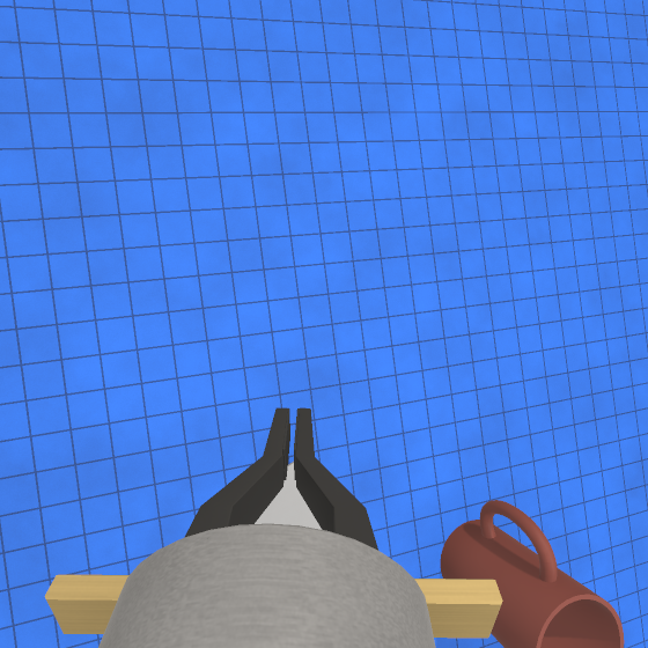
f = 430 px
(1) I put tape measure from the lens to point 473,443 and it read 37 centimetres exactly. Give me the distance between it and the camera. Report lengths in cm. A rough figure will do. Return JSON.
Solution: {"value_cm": 37}
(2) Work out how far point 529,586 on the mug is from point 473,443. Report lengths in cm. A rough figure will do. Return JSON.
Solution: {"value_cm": 11}
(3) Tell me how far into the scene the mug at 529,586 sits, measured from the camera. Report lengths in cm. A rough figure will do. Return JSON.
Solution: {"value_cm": 28}
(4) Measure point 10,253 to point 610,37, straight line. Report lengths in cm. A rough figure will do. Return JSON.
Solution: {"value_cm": 56}
